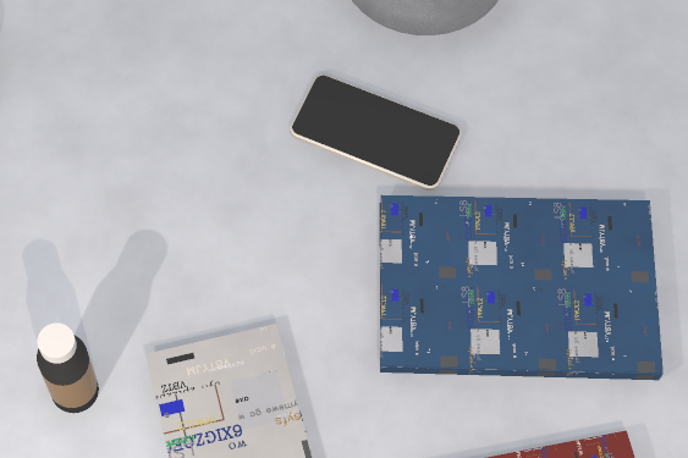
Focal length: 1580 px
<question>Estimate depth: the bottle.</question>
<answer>about 128 cm</answer>
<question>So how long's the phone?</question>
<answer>about 15 cm</answer>
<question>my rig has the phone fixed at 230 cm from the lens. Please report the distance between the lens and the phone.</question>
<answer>230 cm</answer>
